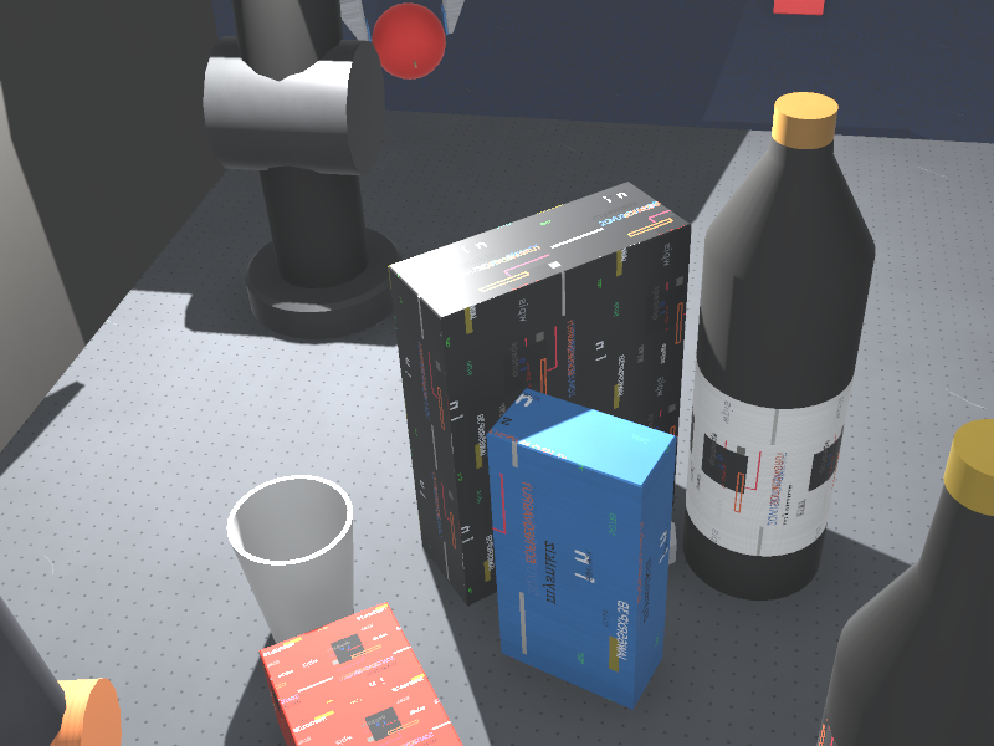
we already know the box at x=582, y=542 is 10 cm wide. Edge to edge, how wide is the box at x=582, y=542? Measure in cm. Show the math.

Real size ≈ 10.0 cm, as given
Answer: 10.0 cm
